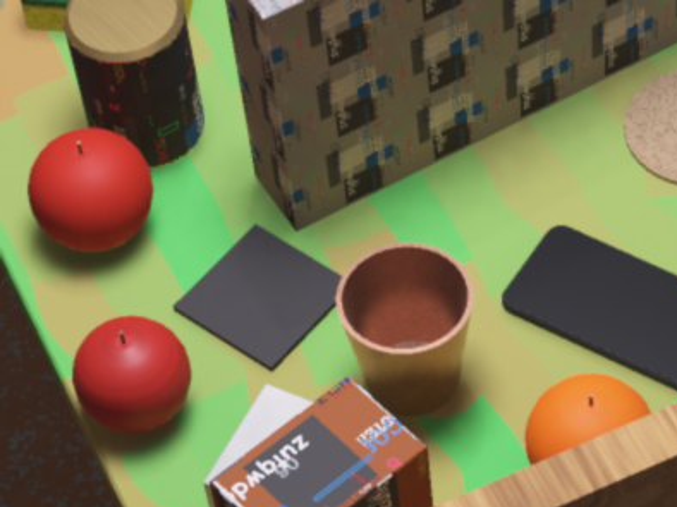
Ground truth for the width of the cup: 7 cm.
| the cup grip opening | 7 cm |
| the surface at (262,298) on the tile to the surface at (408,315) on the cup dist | 9 cm |
